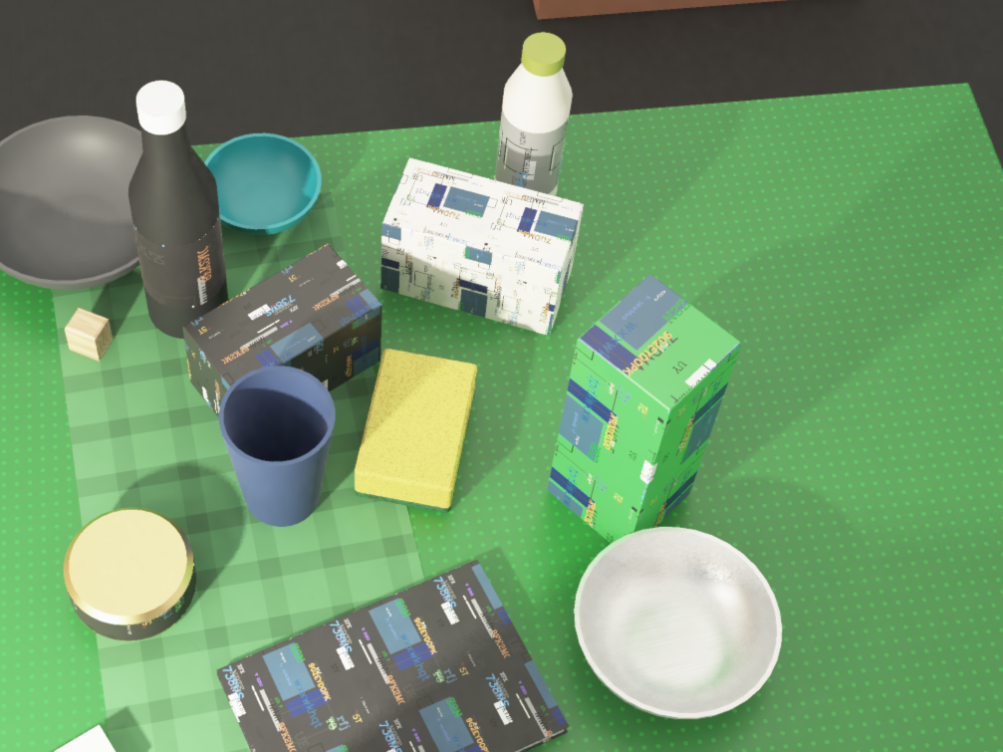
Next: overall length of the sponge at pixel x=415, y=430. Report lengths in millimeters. Approx. 108 millimetres.
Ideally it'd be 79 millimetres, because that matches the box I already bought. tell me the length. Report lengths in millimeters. Approx. 108 millimetres.
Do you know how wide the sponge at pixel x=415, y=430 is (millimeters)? Approx. 68 millimetres.
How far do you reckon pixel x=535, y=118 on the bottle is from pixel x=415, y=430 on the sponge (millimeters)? Approx. 245 millimetres.
